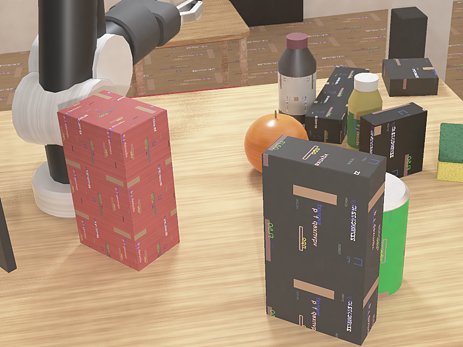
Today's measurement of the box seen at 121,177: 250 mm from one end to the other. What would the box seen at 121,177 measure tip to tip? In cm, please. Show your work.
Physical span = 25.0 cm (from the question)
There's nothing to calculate: the length is 25.0 cm.
